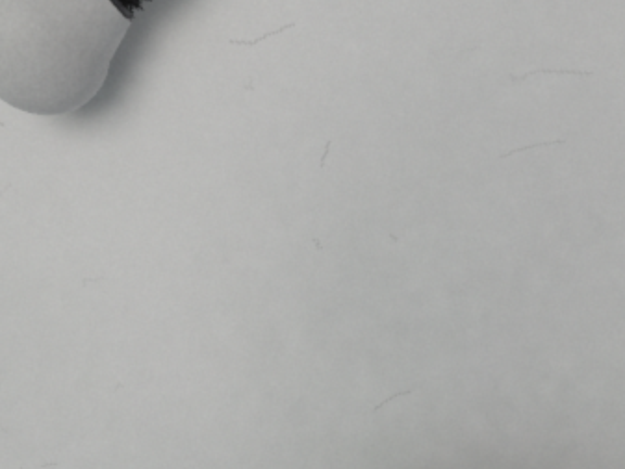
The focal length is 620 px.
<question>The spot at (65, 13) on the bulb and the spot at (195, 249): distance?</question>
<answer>approx. 1.9 inches</answer>
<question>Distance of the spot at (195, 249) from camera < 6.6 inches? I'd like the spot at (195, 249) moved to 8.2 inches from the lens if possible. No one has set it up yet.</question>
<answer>yes</answer>
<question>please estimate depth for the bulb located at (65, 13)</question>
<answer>approx. 4.2 inches</answer>
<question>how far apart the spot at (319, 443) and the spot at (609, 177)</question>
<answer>approx. 3.3 inches</answer>
